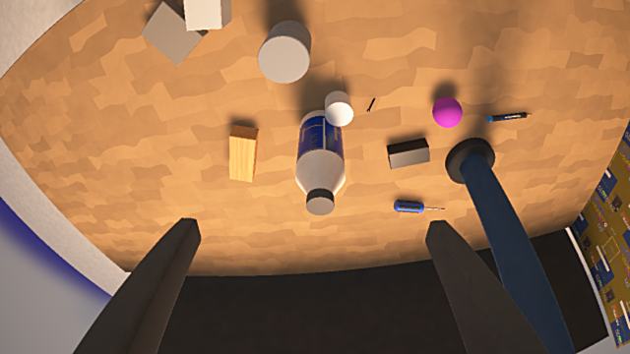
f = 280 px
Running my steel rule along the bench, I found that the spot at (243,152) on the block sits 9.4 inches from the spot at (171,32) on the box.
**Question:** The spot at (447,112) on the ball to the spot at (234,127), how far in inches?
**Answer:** It comes to 14.1 inches.

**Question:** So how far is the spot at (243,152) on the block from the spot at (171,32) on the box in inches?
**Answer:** 9.4 inches

